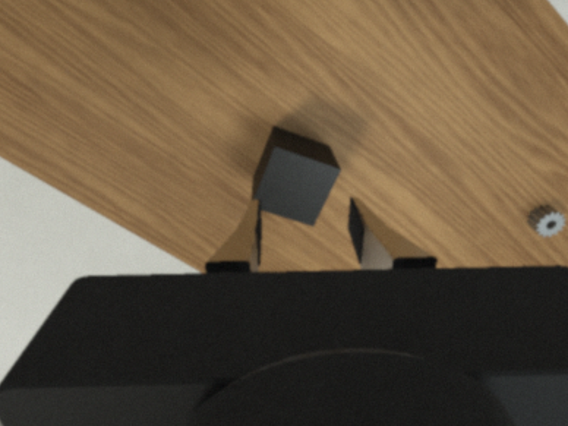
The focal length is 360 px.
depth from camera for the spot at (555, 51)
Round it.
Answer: Roughly 25 centimeters from the viewpoint.
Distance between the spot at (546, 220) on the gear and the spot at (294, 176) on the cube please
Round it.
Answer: About 22 centimeters.
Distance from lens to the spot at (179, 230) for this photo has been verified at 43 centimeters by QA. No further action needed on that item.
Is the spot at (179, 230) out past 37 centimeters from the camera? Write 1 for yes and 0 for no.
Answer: 1
